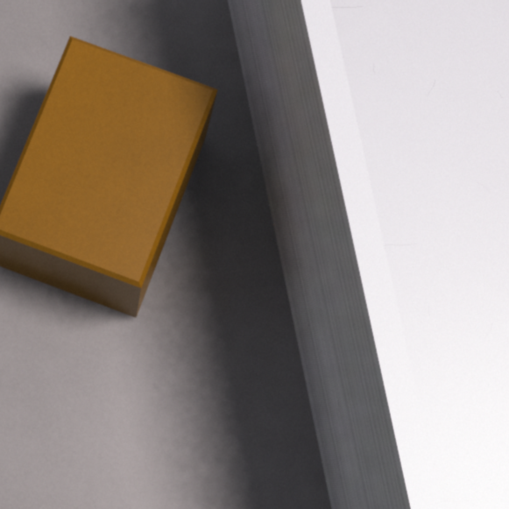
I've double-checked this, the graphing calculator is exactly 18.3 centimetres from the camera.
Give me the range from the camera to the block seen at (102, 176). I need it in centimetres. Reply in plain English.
The block seen at (102, 176) sits 29.1 centimetres from the camera.
